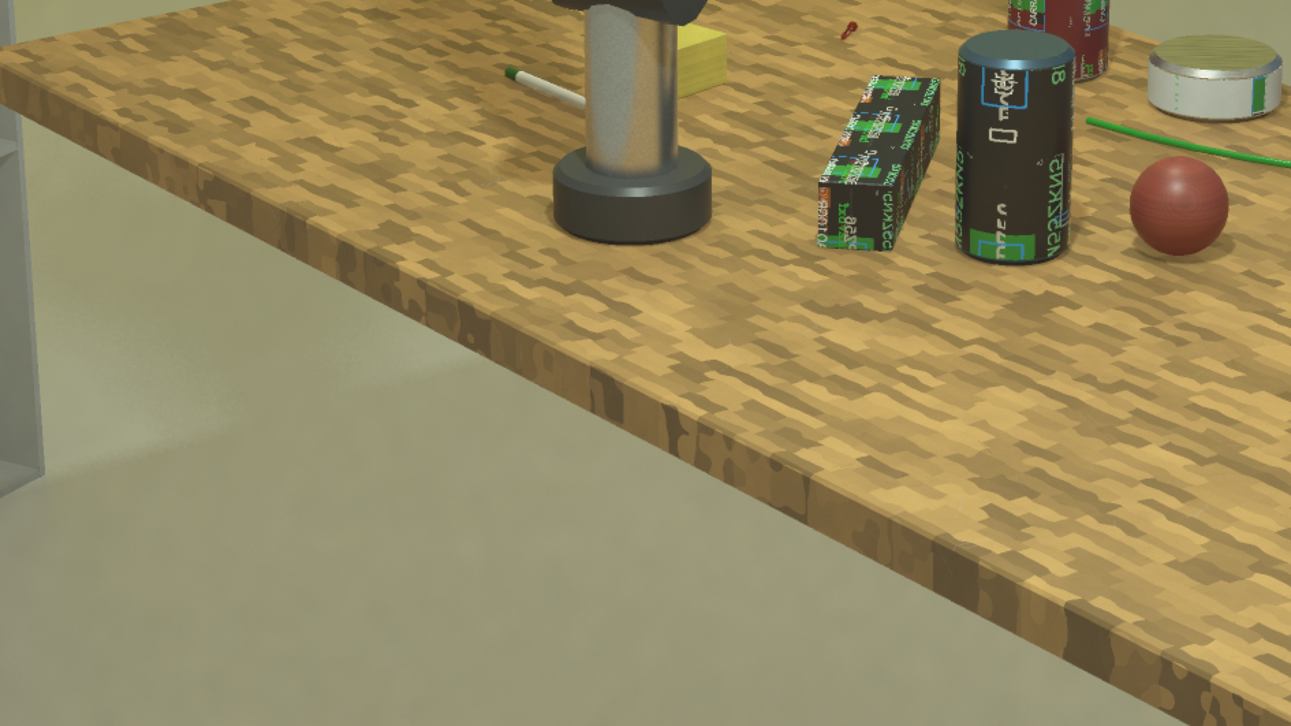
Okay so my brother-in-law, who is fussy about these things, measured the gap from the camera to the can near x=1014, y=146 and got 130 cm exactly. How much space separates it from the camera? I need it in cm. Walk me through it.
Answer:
Distance ≈ 130.0 cm (from the question)
Answer: 130.0 cm
